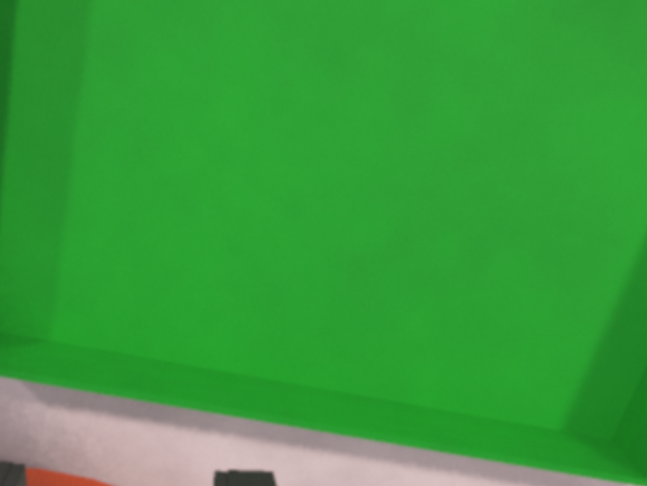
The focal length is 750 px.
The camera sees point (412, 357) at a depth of 30.8cm.
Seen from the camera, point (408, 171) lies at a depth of 28.3cm.
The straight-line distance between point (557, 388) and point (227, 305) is 14.2cm.
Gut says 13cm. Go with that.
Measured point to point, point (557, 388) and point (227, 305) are 14.2cm apart.
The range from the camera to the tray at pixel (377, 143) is 27.9cm.
